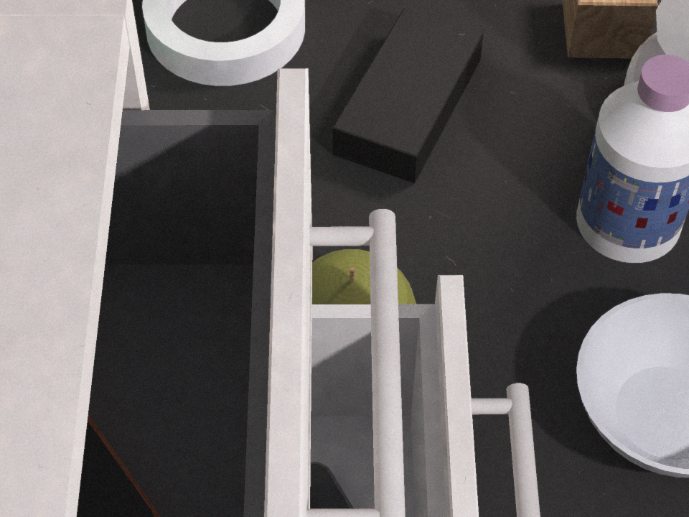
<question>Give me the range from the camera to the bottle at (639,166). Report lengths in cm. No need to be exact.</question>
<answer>77 cm.</answer>
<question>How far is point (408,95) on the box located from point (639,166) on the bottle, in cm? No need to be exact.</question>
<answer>17 cm.</answer>
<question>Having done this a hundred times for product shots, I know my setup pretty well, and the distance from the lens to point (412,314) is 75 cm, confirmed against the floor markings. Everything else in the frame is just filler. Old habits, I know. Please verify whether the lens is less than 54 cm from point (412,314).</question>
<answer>No.</answer>
